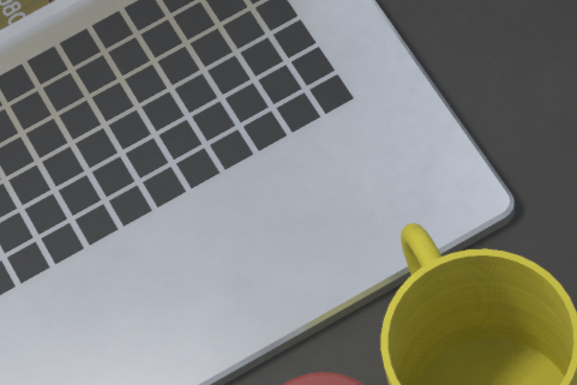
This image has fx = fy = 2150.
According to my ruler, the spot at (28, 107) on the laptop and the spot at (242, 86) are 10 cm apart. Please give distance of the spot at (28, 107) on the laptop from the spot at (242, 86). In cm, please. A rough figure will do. 10 cm
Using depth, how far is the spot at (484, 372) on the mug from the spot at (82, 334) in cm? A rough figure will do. 17 cm
